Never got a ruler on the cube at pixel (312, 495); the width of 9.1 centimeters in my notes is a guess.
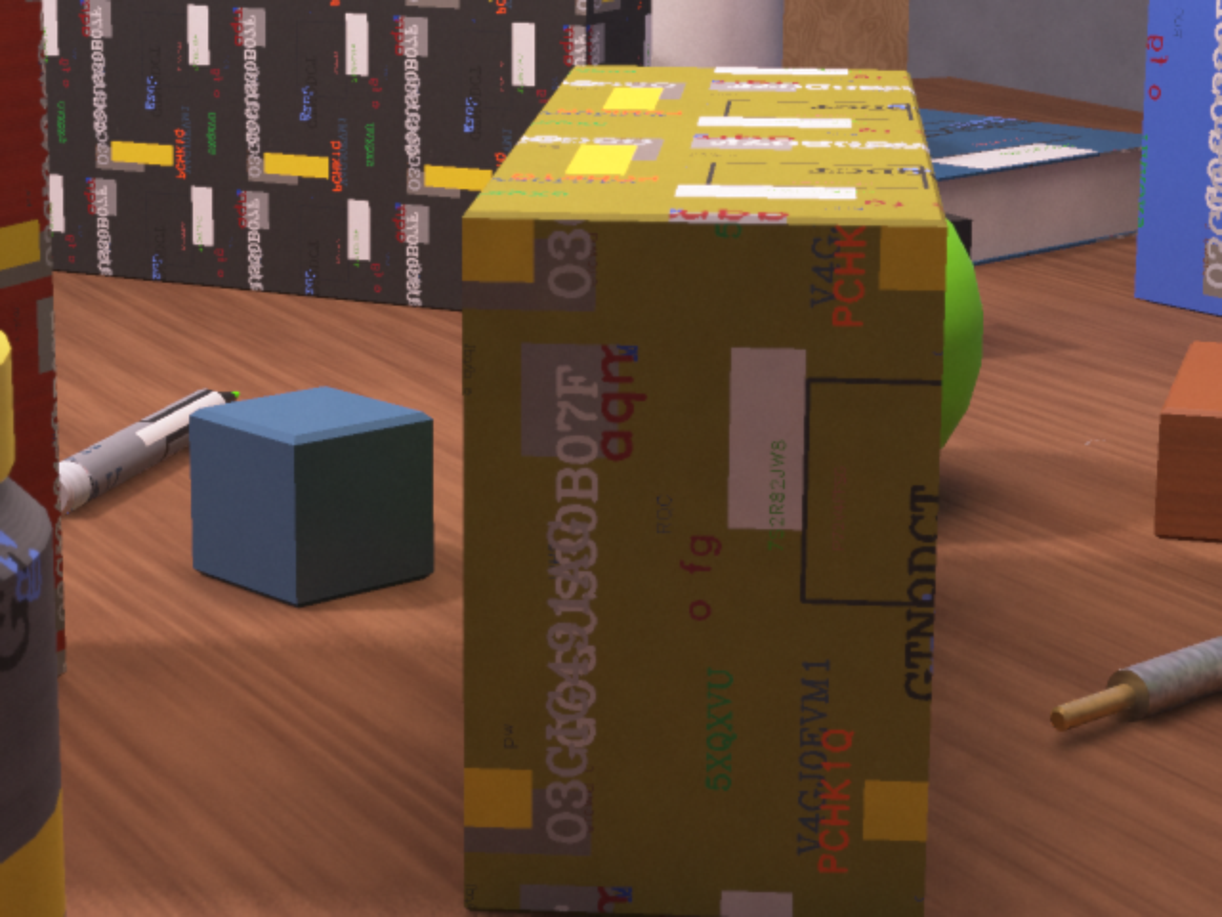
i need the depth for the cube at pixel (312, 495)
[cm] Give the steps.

Physical span ≈ 4.4 cm
Opposite edges: (191, 496), (432, 496)
Span in the image = 432 − 191 = 241 px
Focal length ≈ 3030 px
Depth = focal length × physical span ÷ span in the image = 3030 × 4.4 ÷ 241 = 55.3 cm
